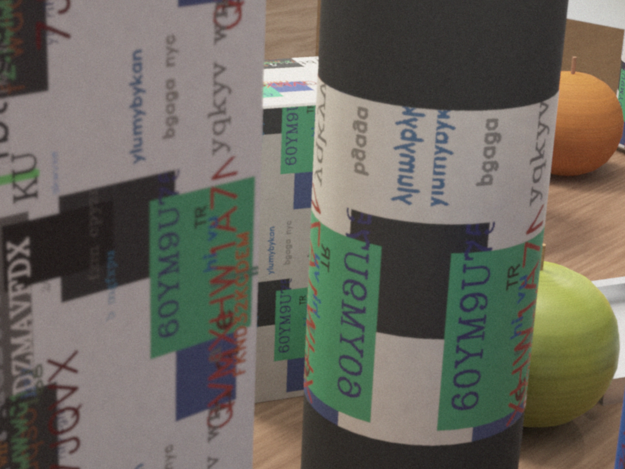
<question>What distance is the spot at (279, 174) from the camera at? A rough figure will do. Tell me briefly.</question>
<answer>52 cm, roughly.</answer>
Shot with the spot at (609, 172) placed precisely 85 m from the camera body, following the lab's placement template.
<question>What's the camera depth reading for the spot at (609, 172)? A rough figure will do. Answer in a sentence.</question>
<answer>About 85 cm, going by the photo. Is 85 m a typo?</answer>
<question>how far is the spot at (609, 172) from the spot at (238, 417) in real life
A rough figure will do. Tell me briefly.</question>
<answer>Just about 59 cm.</answer>
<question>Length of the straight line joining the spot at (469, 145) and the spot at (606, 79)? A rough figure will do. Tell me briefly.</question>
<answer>Approximately 448 cm.</answer>
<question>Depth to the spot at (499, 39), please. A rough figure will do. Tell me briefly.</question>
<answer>40 cm from the camera.</answer>
